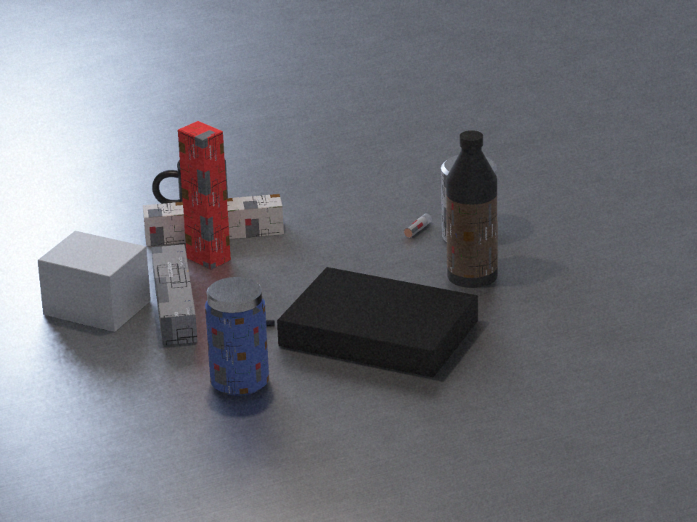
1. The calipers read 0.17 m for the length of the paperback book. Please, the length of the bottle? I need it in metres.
approximately 0.21 m
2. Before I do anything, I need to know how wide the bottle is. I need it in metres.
approximately 0.06 m
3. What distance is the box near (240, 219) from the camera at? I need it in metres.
approximately 3.29 m
